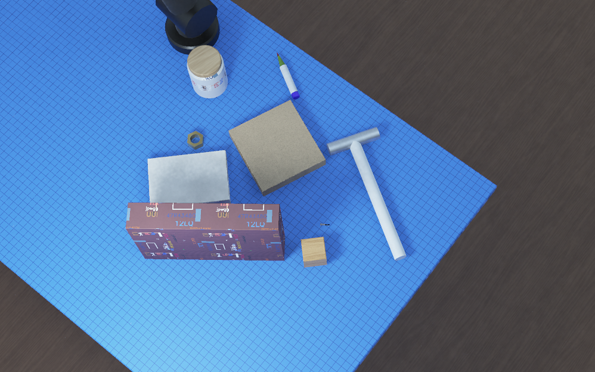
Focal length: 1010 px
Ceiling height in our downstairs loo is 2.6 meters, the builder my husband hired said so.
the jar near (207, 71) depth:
2.1 meters.
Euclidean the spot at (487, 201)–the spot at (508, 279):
0.2 meters.
